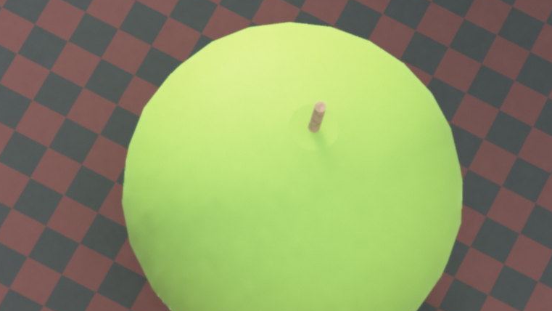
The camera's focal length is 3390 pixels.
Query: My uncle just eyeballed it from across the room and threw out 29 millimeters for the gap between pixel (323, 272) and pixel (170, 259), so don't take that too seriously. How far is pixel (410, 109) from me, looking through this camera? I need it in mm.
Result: 710
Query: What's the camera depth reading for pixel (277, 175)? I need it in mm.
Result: 695
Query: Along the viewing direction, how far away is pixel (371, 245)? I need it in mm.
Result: 699
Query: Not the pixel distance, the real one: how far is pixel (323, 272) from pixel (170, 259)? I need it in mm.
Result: 34
